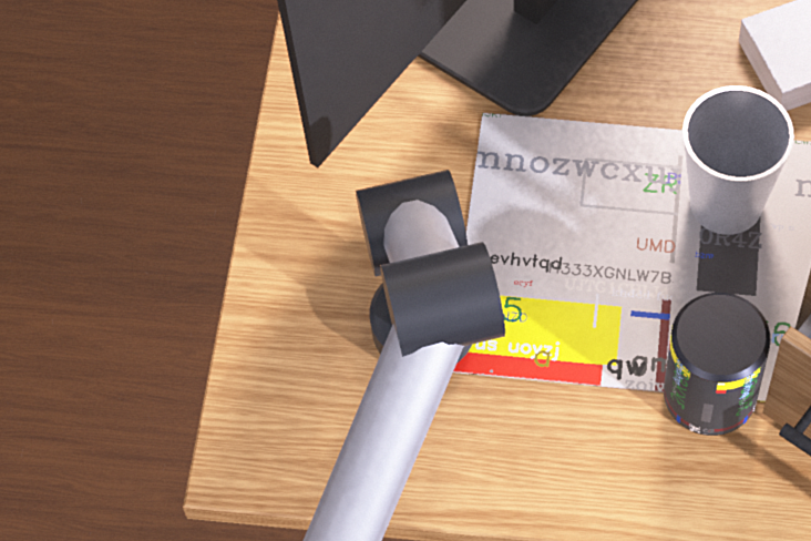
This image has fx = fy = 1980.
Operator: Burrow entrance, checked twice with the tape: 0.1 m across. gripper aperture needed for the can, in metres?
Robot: The can has a width of 0.07 m.
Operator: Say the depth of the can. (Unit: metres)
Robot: The depth of the can is 1.46 m.
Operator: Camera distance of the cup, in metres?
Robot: Along the camera's viewing axis, the cup is 1.63 m out.
